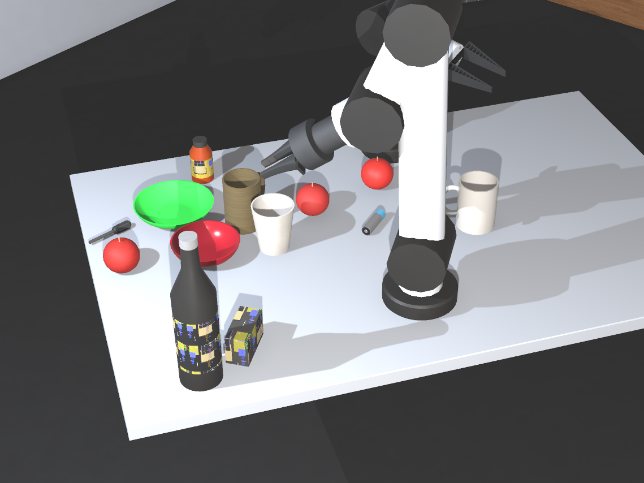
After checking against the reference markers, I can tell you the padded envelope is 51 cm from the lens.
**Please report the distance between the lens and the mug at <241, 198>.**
226 cm

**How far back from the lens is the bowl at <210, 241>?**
228 cm

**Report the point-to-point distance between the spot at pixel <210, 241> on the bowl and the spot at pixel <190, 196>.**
16 cm

